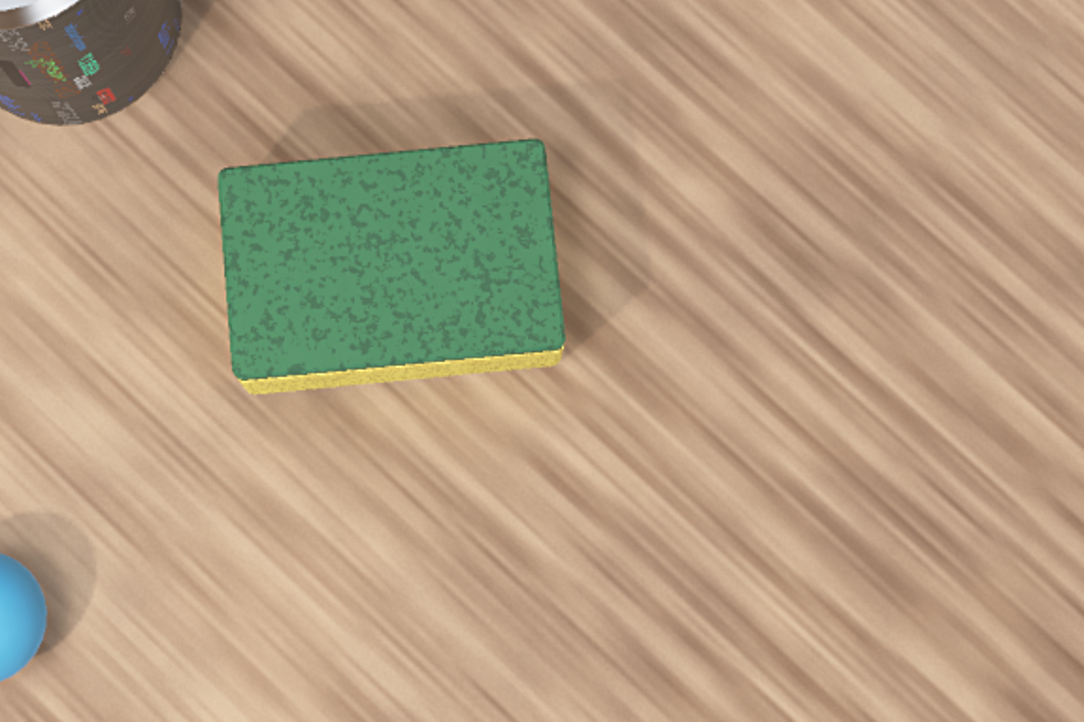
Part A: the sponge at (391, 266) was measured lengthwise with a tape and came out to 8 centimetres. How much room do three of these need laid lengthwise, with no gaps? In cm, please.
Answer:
24
